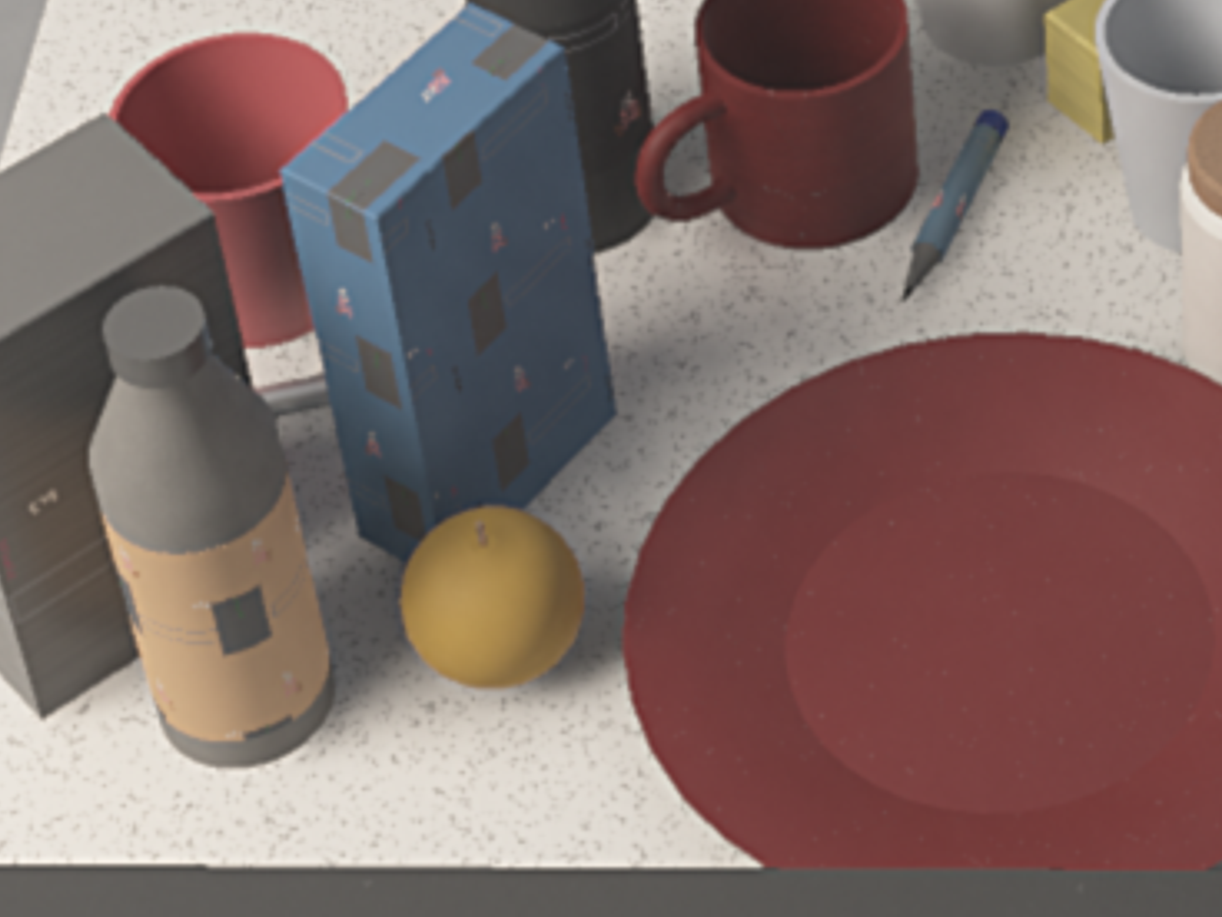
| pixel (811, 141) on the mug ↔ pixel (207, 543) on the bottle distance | 1 ft |
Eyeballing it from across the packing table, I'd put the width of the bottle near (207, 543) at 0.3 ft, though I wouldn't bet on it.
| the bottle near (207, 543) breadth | 0.2 ft |
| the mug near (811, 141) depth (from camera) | 5 ft |
